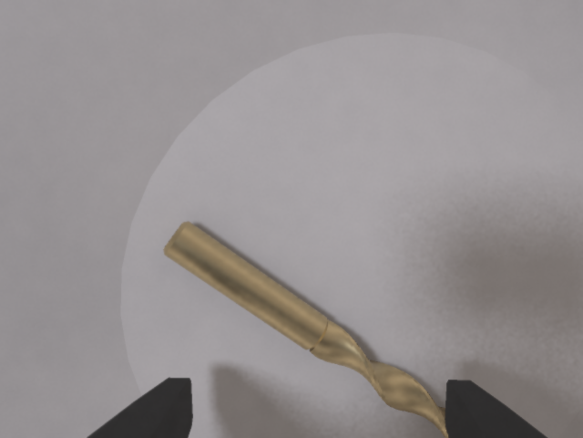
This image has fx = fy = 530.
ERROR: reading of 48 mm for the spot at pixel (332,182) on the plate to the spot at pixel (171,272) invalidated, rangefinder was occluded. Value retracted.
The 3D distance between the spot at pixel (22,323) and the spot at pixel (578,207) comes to 145 mm.
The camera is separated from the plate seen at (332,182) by 134 mm.
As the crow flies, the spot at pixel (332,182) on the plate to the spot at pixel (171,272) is 47 mm.
